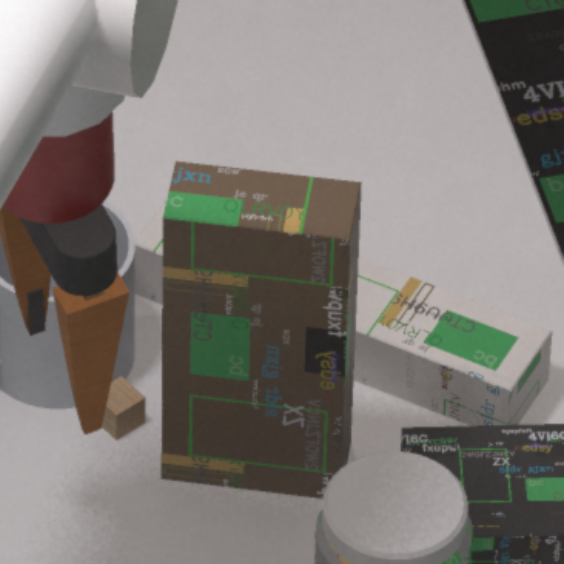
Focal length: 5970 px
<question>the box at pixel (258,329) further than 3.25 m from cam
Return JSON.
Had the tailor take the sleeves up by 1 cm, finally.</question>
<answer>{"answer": false}</answer>
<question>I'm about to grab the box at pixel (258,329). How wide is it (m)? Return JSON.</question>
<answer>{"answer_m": 0.09}</answer>
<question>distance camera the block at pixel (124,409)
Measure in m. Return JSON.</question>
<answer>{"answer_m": 2.92}</answer>
